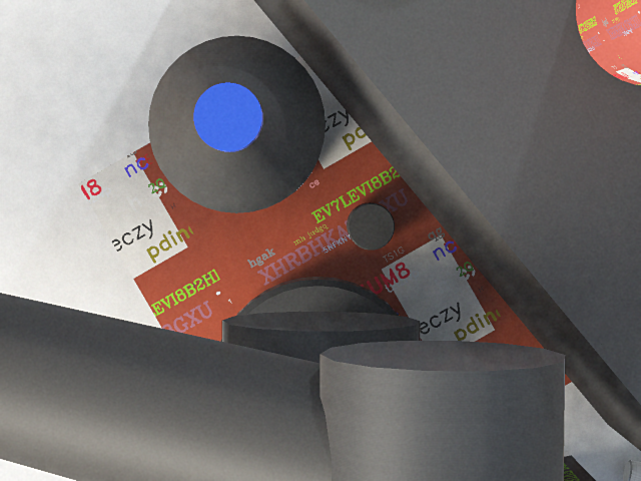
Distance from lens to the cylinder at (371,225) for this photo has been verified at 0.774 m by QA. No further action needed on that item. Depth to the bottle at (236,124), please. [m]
0.526 m
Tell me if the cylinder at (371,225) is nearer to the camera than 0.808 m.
Yes
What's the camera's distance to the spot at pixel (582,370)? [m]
0.672 m
